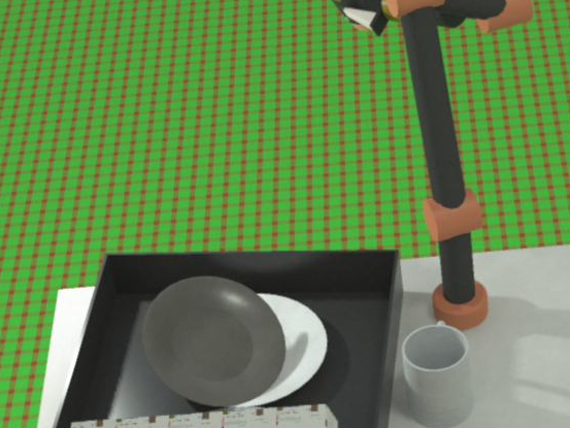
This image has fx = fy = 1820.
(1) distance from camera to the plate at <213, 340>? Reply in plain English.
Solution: 2.34 metres from the camera.
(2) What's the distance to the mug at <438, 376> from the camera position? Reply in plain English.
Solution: 2.19 metres, roughly.
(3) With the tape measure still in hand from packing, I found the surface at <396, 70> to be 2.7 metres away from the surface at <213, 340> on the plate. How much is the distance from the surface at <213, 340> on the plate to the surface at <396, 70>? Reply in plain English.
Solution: I'll go with the given 2.7 metres.
